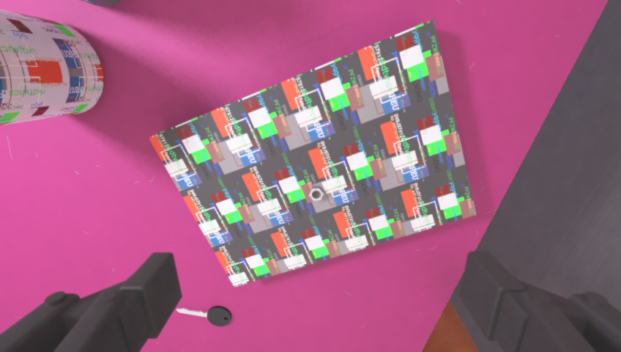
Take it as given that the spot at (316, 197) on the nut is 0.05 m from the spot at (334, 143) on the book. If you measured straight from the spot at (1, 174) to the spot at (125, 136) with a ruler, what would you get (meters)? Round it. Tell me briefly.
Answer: It comes to 0.14 m.
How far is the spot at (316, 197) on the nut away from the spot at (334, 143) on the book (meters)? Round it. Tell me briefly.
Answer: It's 0.05 m.
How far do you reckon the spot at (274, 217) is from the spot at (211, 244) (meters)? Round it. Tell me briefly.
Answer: It comes to 0.07 m.
